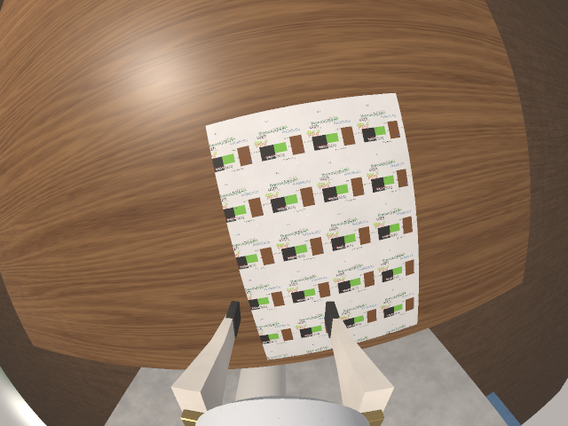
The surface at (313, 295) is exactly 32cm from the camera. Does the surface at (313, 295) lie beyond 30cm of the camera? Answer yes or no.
yes

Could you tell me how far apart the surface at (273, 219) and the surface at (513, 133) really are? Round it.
about 44cm

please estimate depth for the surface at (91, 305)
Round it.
about 33cm

